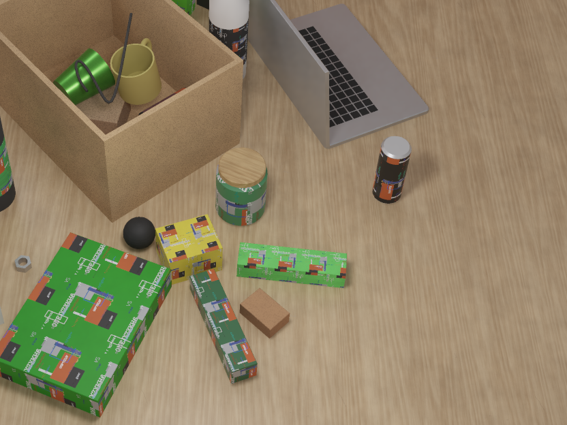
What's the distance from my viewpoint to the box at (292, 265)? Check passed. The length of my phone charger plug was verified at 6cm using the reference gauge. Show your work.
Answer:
True size ≈ 18.3 cm
Opposite edges: (237, 259), (345, 270)
Size in the image = √((345 - 237)² + (270 - 259)²) = 109 px
Focal length ≈ 1080 px
Depth = focal length × true size / size in the image = 1080 × 18.3 / 109 = 181.3 cm
